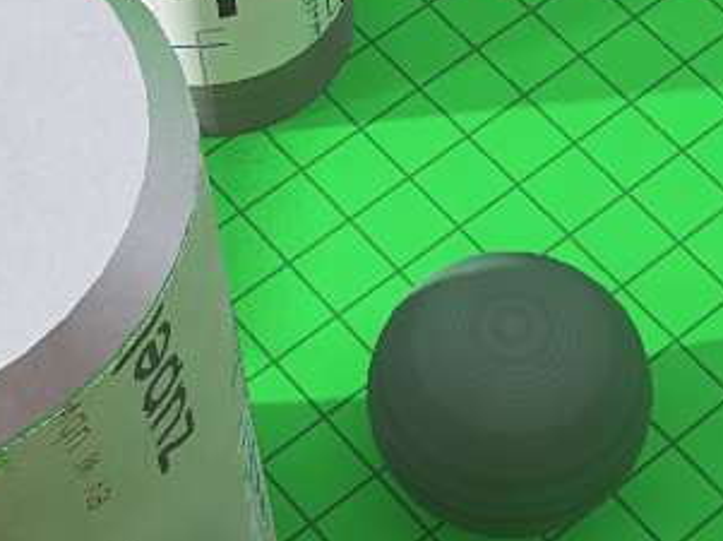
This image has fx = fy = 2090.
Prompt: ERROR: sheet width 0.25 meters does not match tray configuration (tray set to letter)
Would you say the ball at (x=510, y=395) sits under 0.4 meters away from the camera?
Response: yep

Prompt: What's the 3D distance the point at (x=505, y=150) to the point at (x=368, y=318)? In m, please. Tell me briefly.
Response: Around 0.04 meters.

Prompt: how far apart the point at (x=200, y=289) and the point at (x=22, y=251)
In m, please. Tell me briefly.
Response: About 0.02 meters apart.

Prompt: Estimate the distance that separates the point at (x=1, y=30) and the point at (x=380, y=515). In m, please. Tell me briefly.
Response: ~0.13 meters

